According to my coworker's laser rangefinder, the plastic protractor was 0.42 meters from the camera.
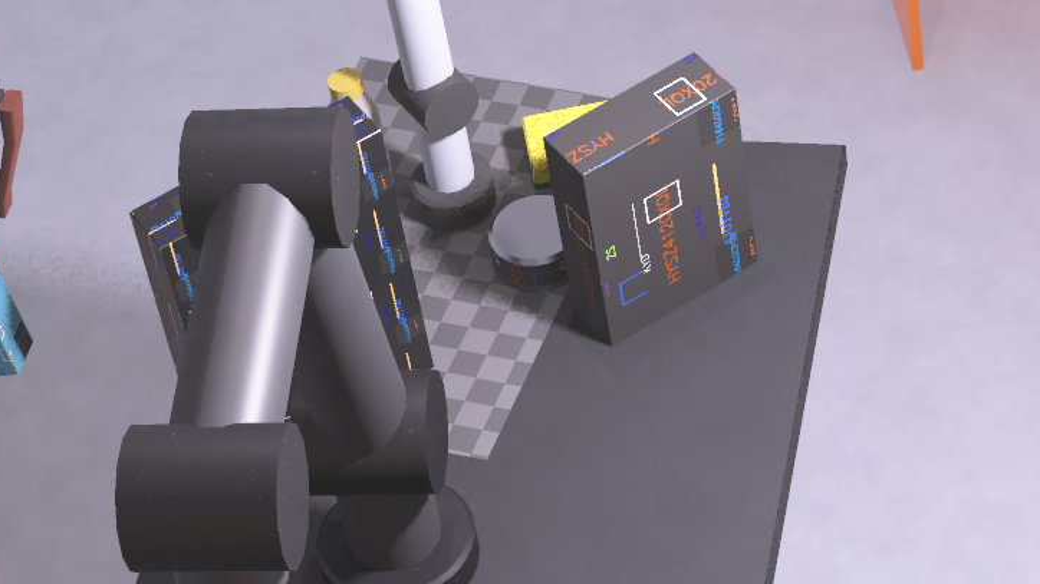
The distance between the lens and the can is 3.26 meters.
